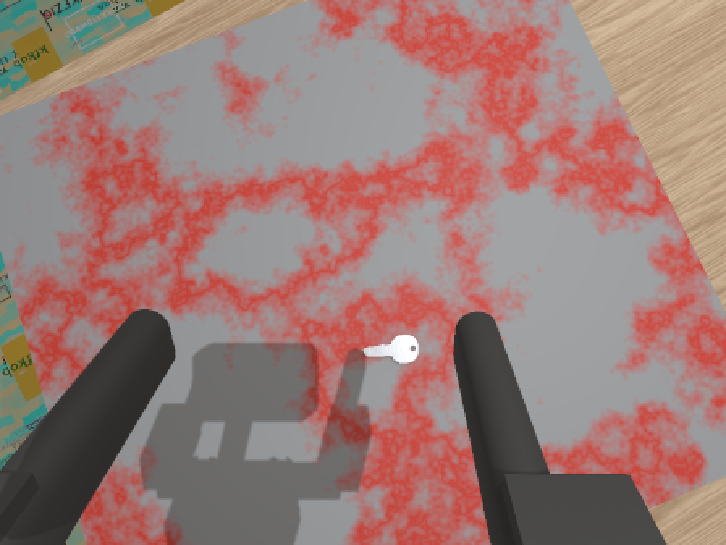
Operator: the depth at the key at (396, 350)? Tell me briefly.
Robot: It's roughly 34.9cm from the lens.
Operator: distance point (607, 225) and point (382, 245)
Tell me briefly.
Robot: ~16.5cm
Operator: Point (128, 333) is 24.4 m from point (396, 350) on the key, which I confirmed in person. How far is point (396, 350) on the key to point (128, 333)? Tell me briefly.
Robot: About 24.4cm, going by the photo. Is 24.4 m a typo?
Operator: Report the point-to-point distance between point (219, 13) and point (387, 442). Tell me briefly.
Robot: Approximately 35.5cm.
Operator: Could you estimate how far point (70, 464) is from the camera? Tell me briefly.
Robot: Somewhere near 9.3cm.
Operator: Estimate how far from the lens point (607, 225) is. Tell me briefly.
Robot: That's 35.6cm.
